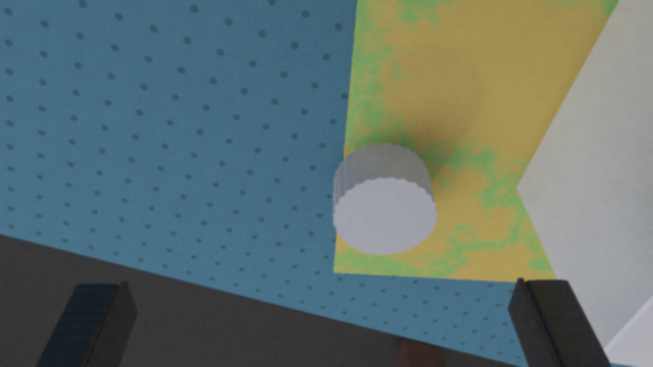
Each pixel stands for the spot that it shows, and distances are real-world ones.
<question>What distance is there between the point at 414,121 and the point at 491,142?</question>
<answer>3.2 cm</answer>
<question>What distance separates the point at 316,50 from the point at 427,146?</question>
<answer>5.8 cm</answer>
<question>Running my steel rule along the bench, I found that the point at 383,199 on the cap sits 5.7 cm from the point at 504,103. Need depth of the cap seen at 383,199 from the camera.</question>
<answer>18.5 cm</answer>
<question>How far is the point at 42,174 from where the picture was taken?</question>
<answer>21.2 cm</answer>
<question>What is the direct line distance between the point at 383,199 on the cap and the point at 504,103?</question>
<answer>5.7 cm</answer>
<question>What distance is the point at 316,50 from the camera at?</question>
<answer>17.6 cm</answer>
